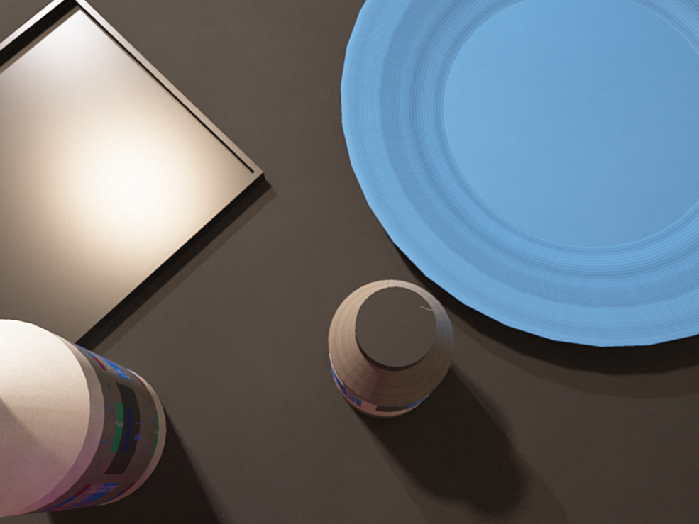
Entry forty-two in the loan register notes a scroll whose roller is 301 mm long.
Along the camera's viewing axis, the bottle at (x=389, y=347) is 281 mm out.
